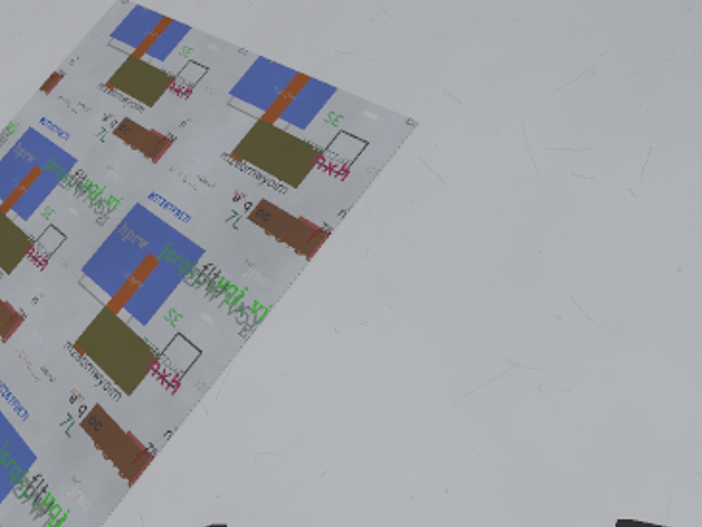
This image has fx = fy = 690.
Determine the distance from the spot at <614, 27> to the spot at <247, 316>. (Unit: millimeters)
165mm.
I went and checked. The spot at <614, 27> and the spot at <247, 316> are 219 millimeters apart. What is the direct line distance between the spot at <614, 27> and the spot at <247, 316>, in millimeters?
219mm.
